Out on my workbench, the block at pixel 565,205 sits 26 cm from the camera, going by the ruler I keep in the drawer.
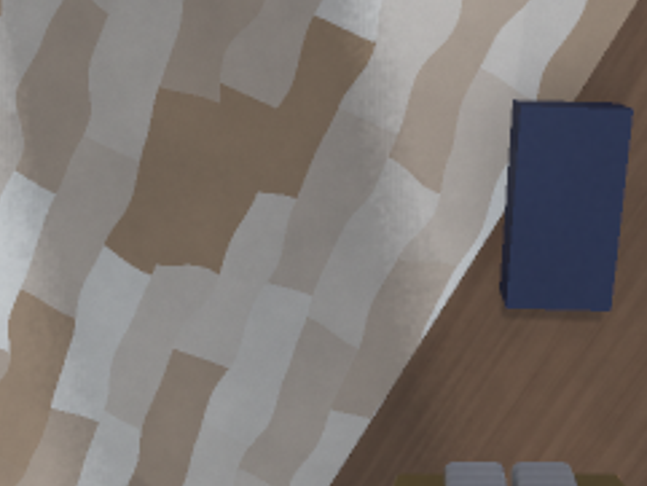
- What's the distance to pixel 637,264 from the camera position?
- 28.2 cm.
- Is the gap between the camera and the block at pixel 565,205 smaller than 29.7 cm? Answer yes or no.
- Yes.
